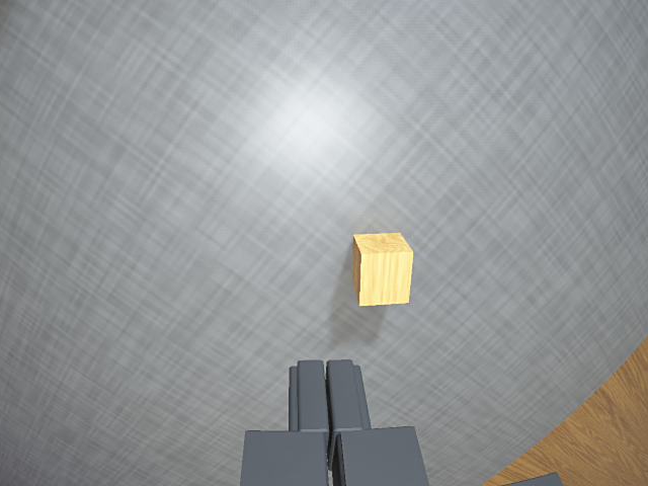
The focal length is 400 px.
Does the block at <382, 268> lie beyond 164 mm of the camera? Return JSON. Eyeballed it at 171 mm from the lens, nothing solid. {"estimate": true}
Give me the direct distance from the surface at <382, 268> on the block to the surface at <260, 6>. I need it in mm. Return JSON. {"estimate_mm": 167}
